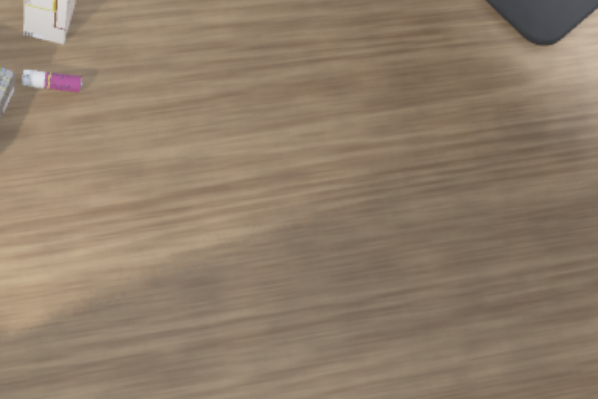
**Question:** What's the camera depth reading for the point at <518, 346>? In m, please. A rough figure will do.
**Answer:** Approximately 1.3 metres

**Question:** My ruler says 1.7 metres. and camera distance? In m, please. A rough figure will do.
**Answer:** 1.7 metres

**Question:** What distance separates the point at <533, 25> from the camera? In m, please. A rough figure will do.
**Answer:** Approximately 1.8 metres

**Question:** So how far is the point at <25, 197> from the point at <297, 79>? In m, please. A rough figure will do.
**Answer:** Approximately 0.3 metres

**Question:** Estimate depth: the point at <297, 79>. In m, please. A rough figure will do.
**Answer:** Approximately 1.8 metres

